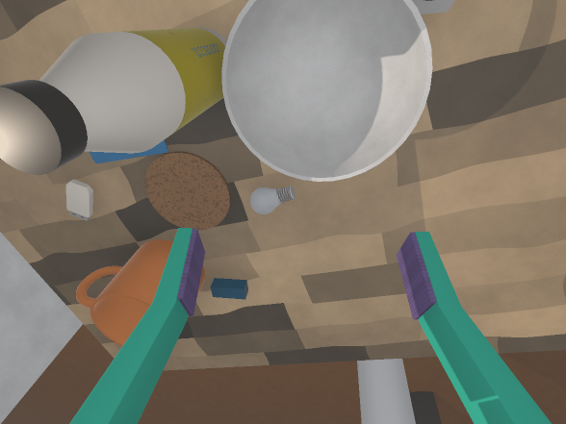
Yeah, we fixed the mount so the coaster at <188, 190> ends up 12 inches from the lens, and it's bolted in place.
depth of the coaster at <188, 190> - 12 inches
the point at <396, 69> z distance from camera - 8.2 inches
